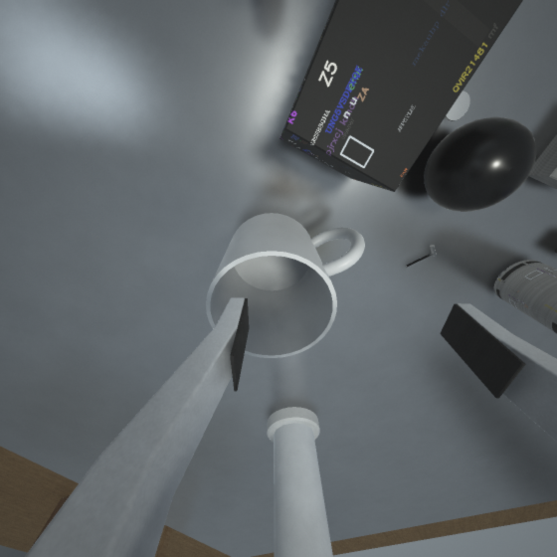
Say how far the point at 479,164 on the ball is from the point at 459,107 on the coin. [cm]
Measured in 3D, the distance from the point at 479,164 on the ball to the point at 459,107 on the coin is 7.2 centimeters.
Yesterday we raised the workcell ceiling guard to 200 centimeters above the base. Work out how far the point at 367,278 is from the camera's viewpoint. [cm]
Seen from the camera, the point at 367,278 lies at a depth of 26.6 centimeters.
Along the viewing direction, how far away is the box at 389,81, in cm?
Seen from the camera, the box at 389,81 lies at a depth of 11.2 centimeters.
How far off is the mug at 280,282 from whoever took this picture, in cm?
Along the camera's viewing axis, the mug at 280,282 is 26.1 centimeters out.
